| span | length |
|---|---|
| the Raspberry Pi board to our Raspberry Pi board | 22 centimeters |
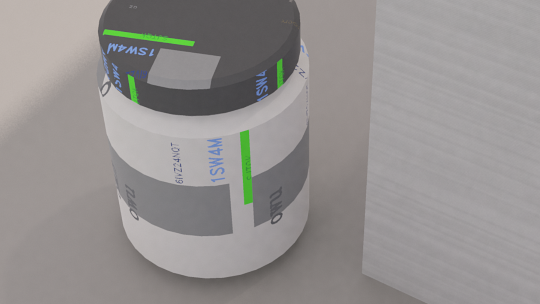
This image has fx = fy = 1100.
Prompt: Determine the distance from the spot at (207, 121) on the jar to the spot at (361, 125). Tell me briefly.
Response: roughly 12.6 centimeters

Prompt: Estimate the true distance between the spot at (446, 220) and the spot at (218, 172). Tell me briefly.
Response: About 7.6 centimeters, straight-line.

